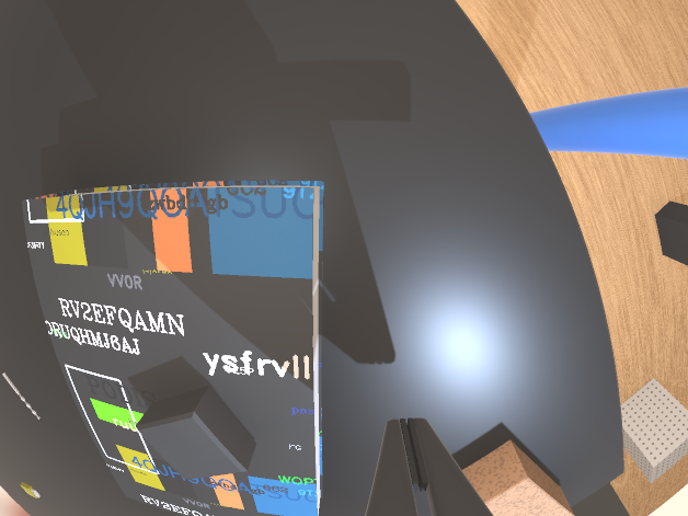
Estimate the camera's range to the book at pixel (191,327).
10.7 cm
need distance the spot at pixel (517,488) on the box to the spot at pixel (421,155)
17.2 cm
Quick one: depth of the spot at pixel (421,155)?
12 cm
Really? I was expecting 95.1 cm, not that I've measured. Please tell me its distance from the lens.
12 cm
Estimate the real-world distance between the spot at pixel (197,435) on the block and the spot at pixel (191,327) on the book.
3.9 cm
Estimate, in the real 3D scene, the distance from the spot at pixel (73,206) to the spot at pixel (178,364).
7.2 cm
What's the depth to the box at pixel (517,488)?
13.3 cm
